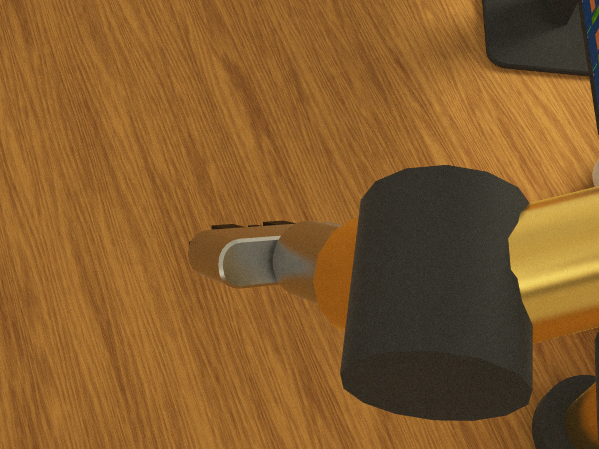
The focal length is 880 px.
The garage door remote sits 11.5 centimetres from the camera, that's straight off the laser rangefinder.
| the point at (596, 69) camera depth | 101.4 centimetres |
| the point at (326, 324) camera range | 98.6 centimetres |
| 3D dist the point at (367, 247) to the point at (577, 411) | 54.4 centimetres |
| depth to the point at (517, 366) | 39.1 centimetres |
